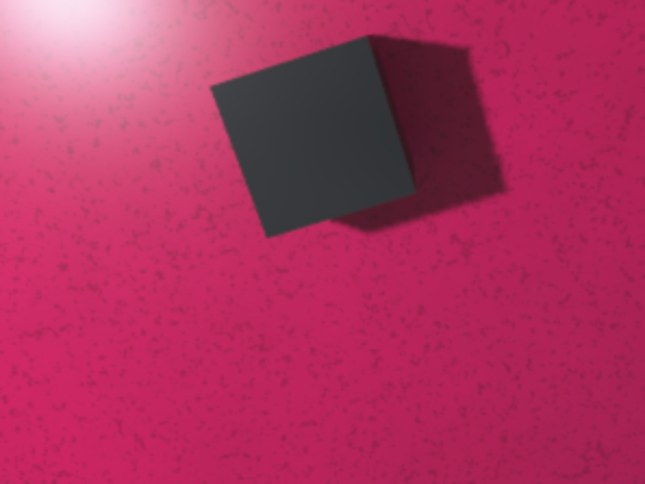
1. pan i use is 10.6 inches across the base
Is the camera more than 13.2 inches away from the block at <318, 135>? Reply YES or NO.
NO
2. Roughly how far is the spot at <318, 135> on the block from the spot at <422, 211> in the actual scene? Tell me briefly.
Roughly 3 inches.
